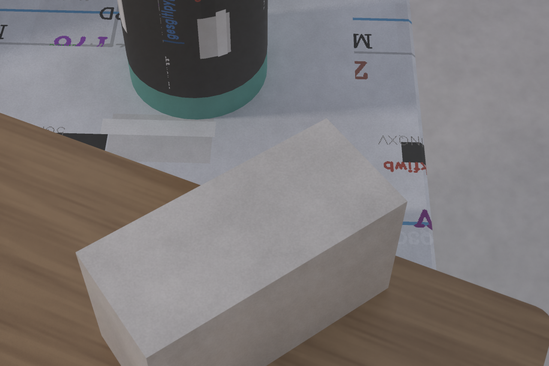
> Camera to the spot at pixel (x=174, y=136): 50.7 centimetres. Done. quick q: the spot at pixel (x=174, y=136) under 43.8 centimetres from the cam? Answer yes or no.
no
